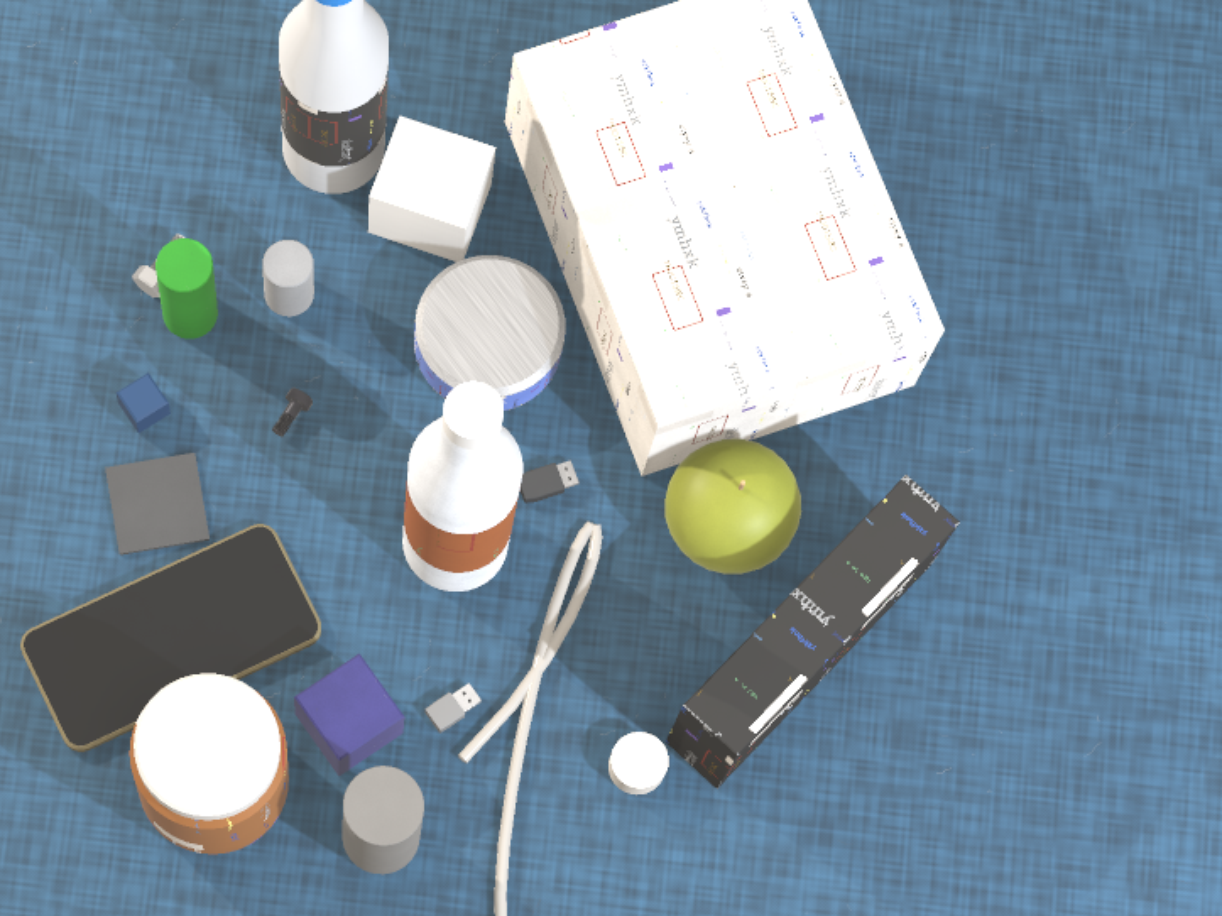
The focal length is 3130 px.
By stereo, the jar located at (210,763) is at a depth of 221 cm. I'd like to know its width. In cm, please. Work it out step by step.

Depth ≈ 221.0 cm, as given
Edge pixels: (130, 763), (286, 763)
Apparent span = 286 - 130 = 156 px
Actual span = depth × apparent span / focal length = 221.0 × 156 / 3130 = 11.0 cm
